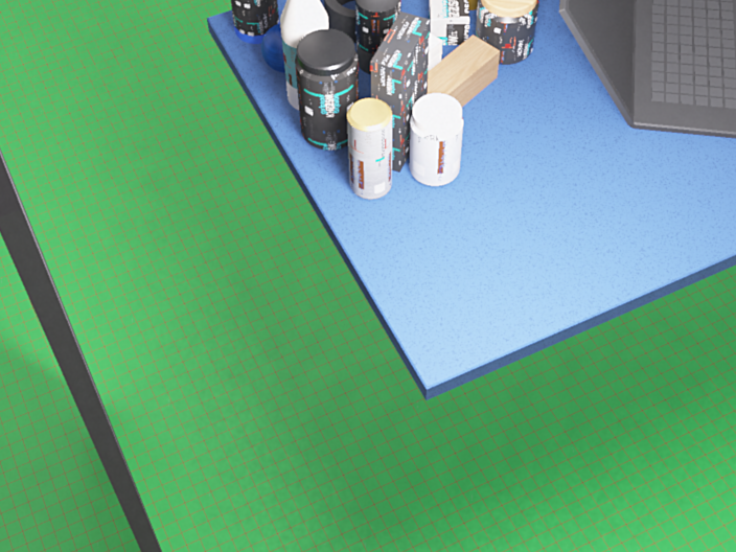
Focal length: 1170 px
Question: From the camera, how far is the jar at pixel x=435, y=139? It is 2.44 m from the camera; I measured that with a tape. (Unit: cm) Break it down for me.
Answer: Distance = 244.0 cm (from the question)
Answer: 244.0 cm
